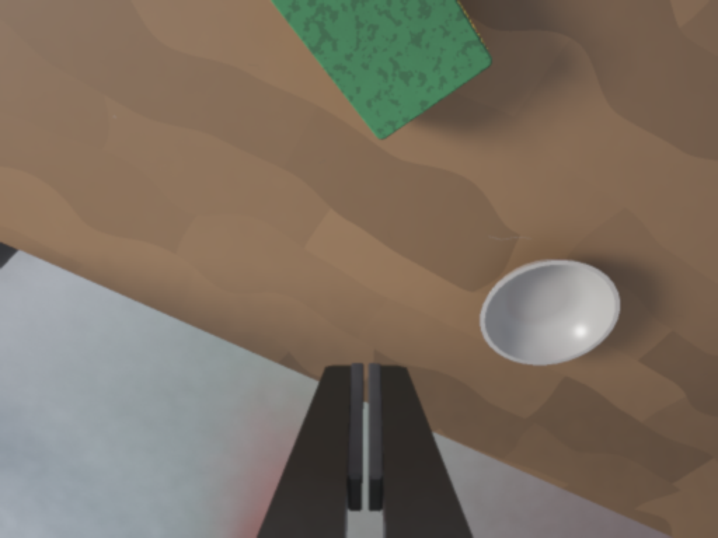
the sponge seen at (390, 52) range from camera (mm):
271
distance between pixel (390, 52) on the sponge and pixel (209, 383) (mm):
1204
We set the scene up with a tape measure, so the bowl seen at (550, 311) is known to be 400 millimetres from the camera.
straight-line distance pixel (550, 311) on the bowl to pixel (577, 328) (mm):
22
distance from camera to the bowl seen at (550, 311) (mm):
400
